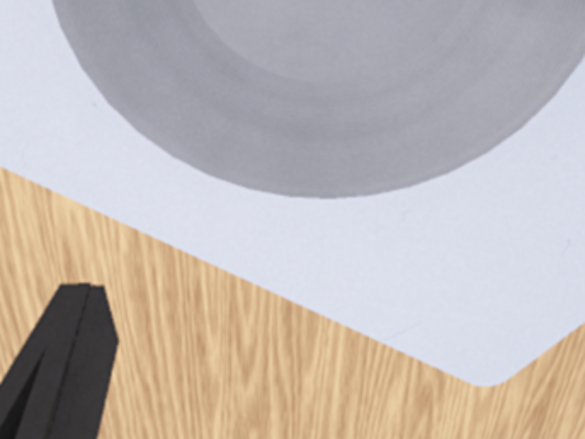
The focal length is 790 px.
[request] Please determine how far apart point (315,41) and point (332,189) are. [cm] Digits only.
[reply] 4.9
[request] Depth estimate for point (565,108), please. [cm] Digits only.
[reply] 26.3
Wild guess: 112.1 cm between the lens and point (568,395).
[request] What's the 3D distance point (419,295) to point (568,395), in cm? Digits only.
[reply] 10.3
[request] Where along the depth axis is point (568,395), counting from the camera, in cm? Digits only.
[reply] 36.9
